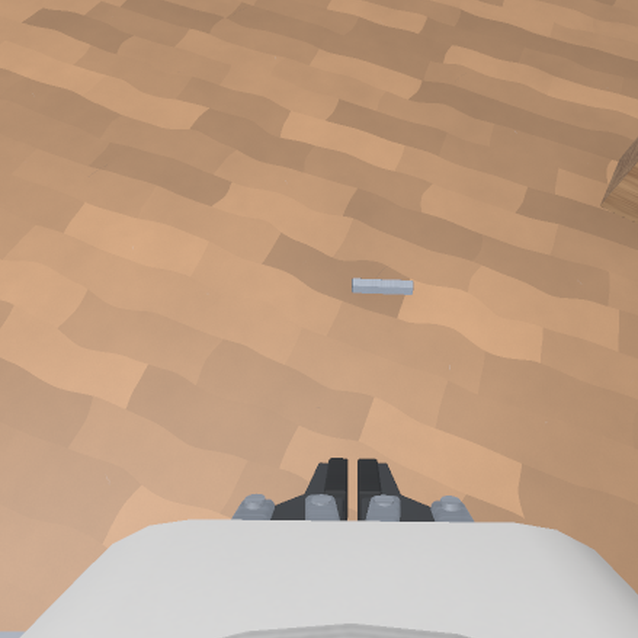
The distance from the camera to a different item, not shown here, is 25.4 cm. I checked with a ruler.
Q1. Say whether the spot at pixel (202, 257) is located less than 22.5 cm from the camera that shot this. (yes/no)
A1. no

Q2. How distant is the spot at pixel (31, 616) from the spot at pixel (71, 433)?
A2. ~7.4 cm

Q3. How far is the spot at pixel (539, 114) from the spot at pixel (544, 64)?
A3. ~6.4 cm

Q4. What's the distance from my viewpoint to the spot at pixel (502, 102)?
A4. ~34.2 cm

